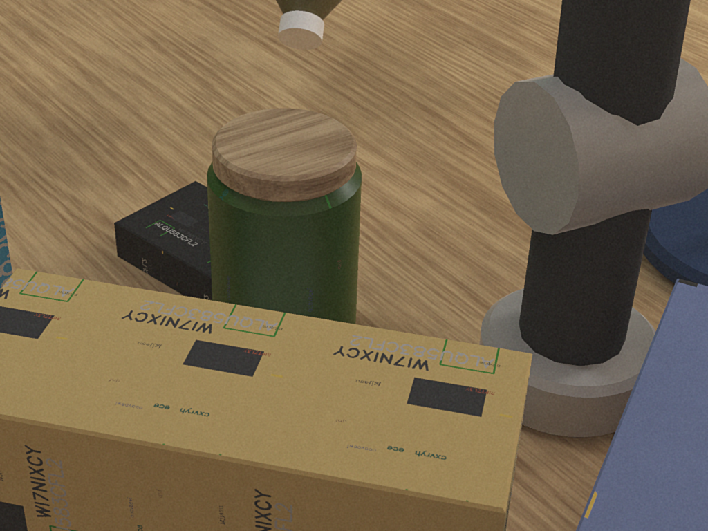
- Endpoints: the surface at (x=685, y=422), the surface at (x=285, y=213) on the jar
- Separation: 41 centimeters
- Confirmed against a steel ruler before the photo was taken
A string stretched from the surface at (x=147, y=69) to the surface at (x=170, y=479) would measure 97.1 centimeters.
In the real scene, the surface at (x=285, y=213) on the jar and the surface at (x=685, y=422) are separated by 41 centimeters, point to point.
